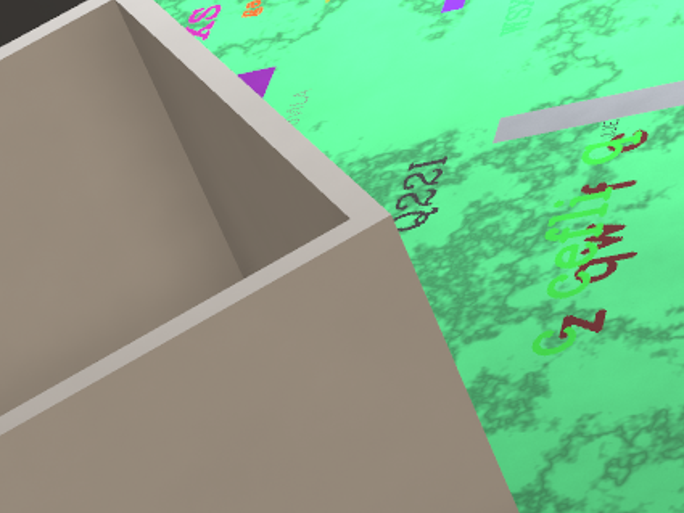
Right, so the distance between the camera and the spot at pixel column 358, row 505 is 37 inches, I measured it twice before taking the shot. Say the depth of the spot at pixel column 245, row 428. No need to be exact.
36 inches from the camera.
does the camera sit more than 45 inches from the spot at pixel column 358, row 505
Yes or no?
No
